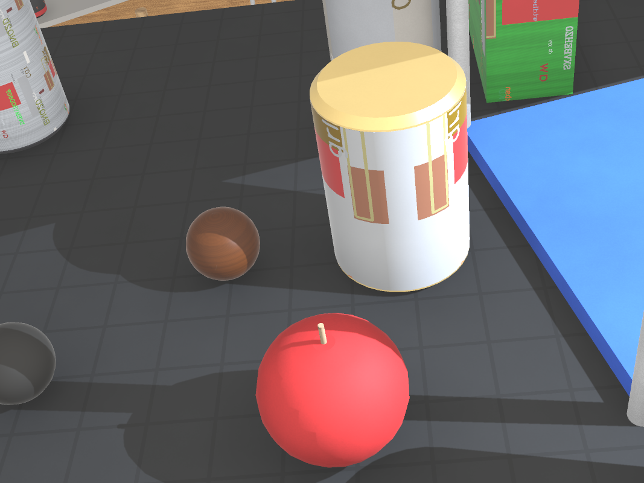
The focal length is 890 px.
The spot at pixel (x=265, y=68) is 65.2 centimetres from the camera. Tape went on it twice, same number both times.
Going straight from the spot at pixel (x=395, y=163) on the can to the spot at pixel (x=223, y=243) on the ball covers 10.9 centimetres.
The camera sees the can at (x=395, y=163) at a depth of 40.4 centimetres.
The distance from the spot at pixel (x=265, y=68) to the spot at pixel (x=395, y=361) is 34 centimetres.
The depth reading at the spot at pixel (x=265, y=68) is 65.2 centimetres.
